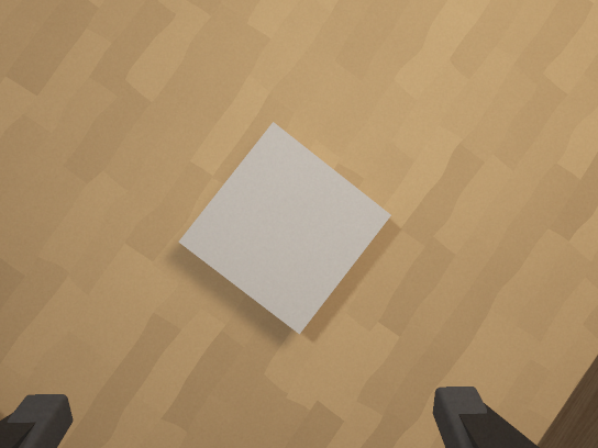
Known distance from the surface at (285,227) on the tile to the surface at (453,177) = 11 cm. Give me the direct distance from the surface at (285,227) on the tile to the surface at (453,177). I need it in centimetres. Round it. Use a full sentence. Measured in 3D, the distance from the surface at (285,227) on the tile to the surface at (453,177) is 11 cm.
